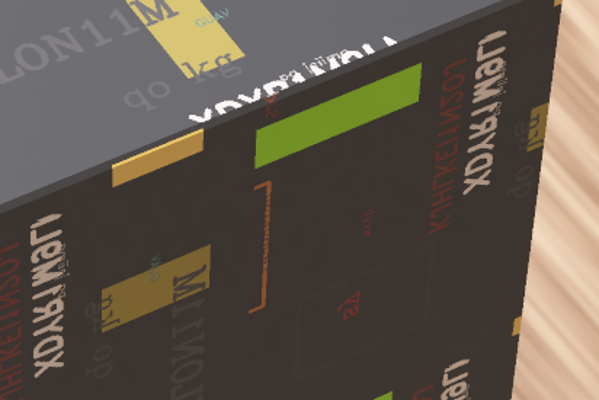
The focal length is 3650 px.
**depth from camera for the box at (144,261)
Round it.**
It's 48 centimeters away.

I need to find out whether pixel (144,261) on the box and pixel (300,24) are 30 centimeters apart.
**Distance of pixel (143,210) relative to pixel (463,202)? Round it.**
Straight line: 6 centimeters.

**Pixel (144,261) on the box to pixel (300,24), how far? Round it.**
Roughly 4 centimeters.

